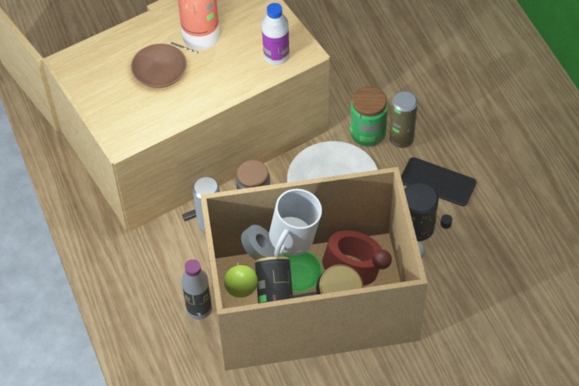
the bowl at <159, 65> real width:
0.11 m
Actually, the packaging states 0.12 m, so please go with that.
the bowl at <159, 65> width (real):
0.12 m
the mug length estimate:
0.14 m
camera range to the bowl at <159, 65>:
2.84 m
